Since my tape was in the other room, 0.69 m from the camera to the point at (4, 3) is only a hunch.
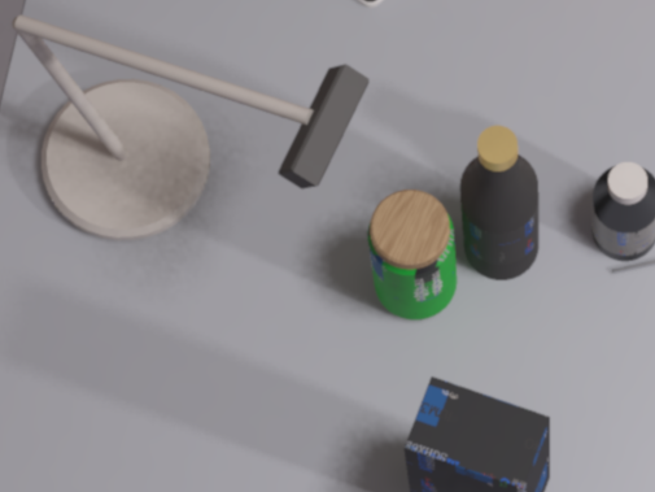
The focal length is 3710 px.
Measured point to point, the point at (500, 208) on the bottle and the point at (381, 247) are 0.09 m apart.
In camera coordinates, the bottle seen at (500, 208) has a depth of 2.8 m.
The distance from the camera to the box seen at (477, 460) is 2.72 m.
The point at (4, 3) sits 3.93 m from the camera.
